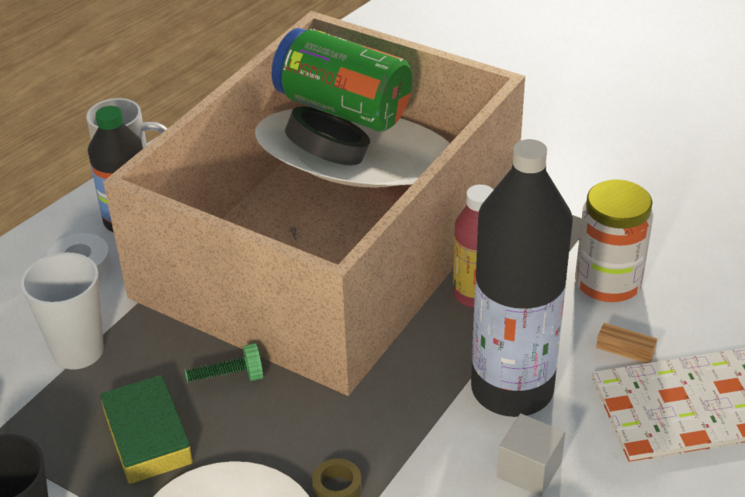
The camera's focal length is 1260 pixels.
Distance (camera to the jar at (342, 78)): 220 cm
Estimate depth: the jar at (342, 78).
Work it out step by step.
Distance from the camera ≈ 220.0 cm (from the question)
No estimate is needed, so the answer is 220.0 cm.
